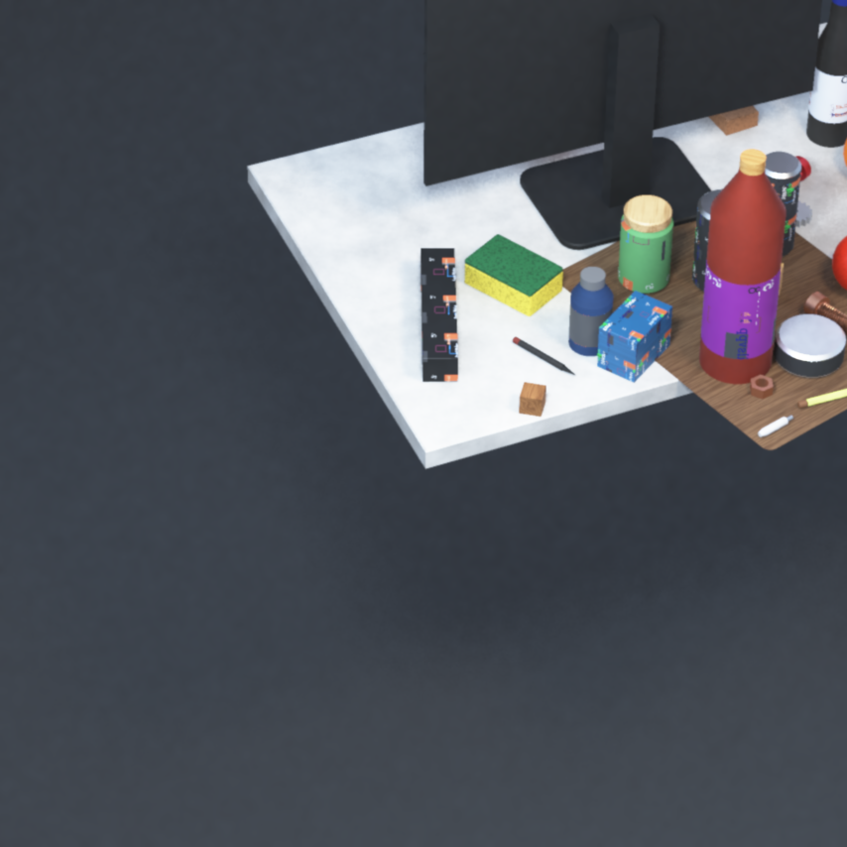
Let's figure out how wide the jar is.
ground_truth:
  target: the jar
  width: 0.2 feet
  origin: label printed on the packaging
0.2 feet.
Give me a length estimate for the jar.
About 0.4 feet.
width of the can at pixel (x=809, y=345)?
About 0.3 feet.
